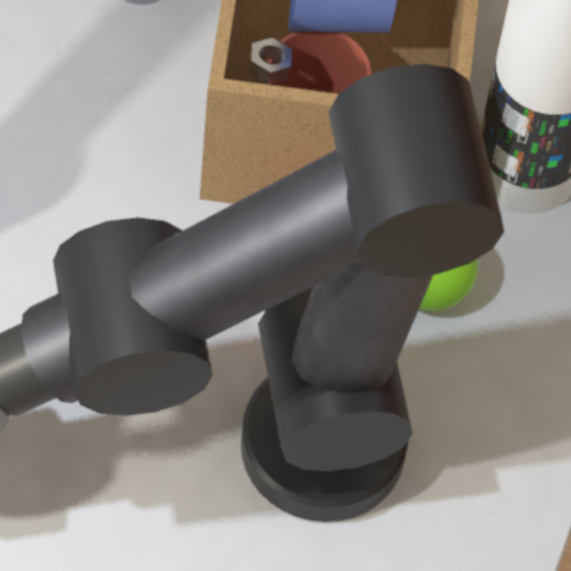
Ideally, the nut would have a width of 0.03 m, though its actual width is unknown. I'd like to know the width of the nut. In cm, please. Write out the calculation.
Depth ≈ 244.4 cm
Endpoints: (249, 56), (289, 66)
Size in pixels = √((289 − 249)² + (66 − 56)²) = 41 px
Focal length ≈ 3060 px
Physical size = depth × size in pixels / focal length = 244.4 × 41 / 3060 = 3.3 cm
